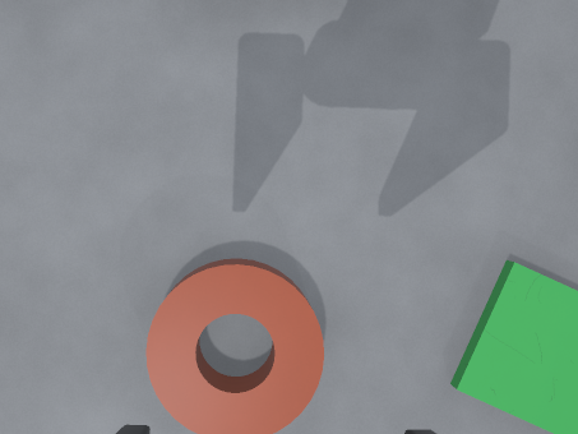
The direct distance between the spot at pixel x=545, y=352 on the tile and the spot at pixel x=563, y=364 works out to 0.9 cm.
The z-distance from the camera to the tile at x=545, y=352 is 24 cm.
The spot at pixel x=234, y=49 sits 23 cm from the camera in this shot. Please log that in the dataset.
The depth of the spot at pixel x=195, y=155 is 23.1 cm.
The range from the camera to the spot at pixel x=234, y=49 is 23 cm.
